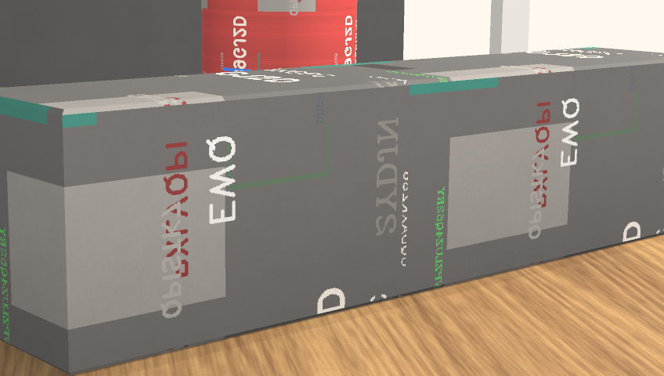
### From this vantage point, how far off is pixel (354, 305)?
0.251 metres or so.

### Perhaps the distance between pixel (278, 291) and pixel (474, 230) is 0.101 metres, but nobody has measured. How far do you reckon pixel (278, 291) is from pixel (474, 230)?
Around 0.054 metres, point to point.

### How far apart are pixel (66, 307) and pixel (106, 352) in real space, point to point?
0.012 metres or so.

